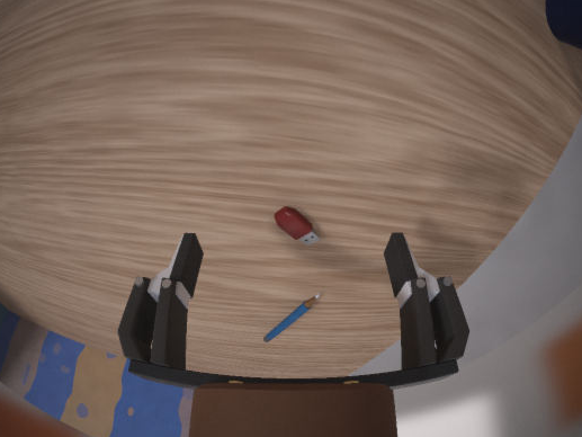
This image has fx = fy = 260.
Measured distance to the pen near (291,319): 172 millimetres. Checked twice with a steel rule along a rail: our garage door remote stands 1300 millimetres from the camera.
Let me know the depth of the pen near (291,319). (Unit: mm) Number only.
172
